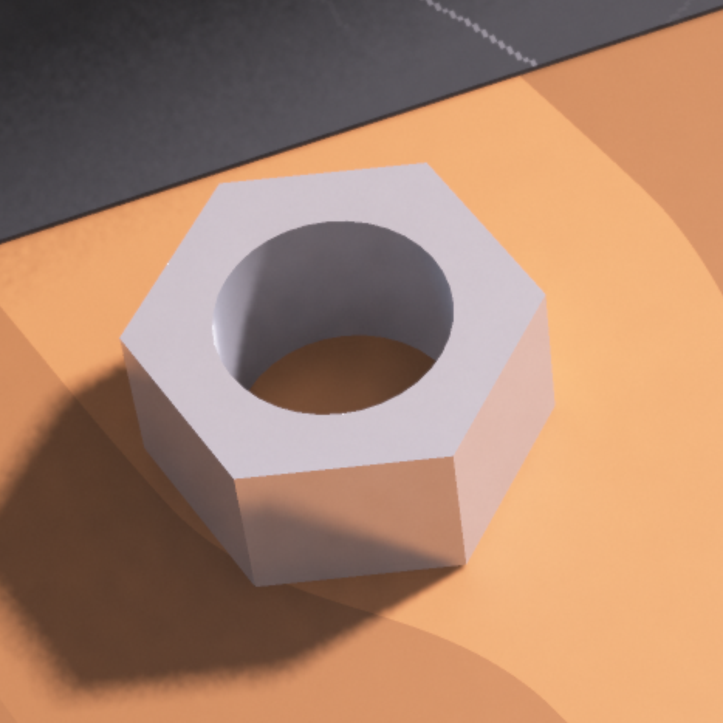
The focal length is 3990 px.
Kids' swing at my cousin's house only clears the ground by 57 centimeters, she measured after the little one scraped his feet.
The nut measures 4 centimeters across.
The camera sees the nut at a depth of 36 centimeters.
